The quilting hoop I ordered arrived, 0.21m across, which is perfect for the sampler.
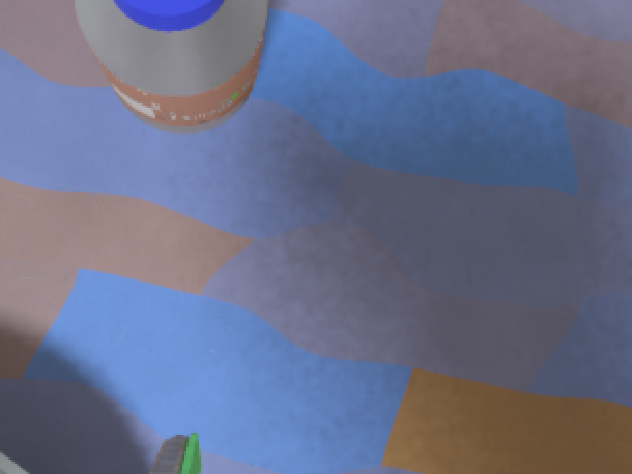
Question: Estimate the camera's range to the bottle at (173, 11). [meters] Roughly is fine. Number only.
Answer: 0.2

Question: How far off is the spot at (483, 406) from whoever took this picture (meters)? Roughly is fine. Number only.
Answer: 0.31

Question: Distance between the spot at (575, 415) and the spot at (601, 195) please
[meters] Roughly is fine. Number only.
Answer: 0.08

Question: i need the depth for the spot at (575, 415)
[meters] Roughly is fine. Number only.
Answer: 0.31

